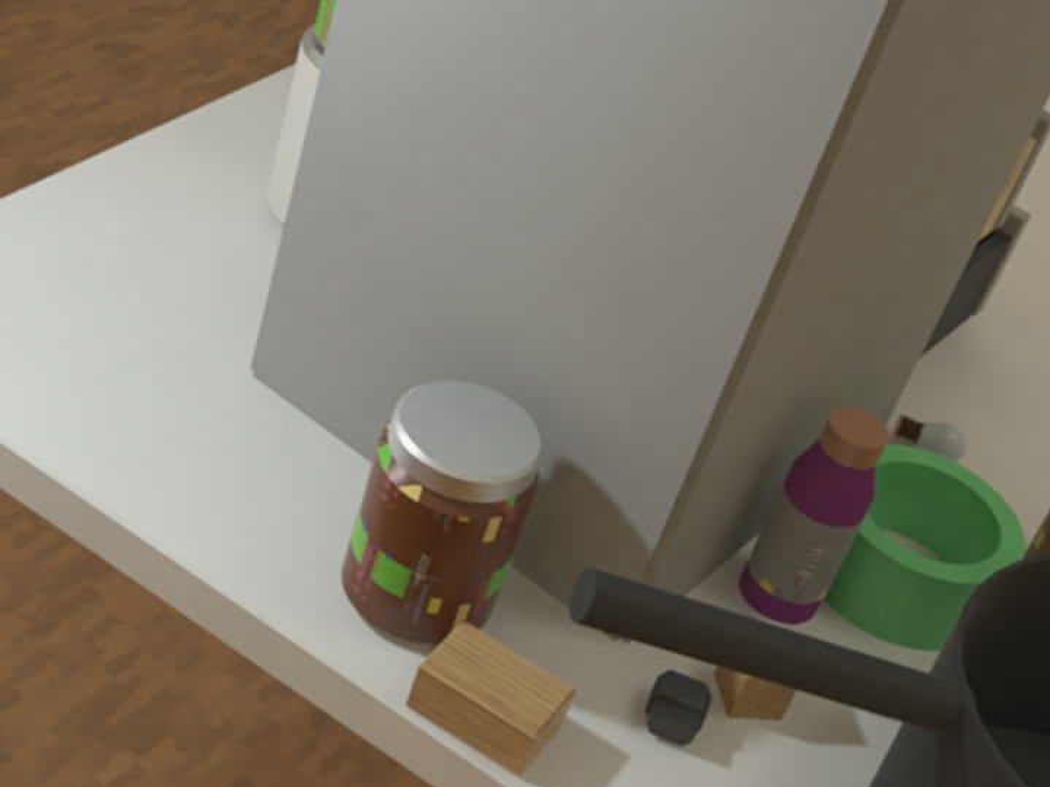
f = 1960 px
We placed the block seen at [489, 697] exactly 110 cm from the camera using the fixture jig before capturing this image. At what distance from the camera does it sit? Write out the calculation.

Distance from the camera ≈ 110.0 cm (given)
No estimate is needed, so the answer is 110.0 cm.
